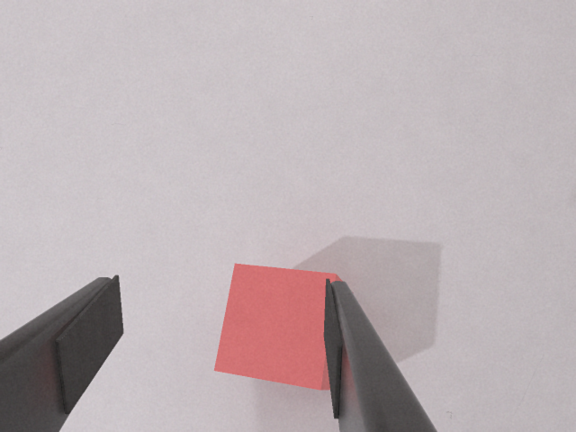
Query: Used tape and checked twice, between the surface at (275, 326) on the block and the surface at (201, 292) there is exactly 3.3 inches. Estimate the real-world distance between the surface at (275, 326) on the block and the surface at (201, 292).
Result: 3.3 inches.
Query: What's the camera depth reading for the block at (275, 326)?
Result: 8.3 inches.
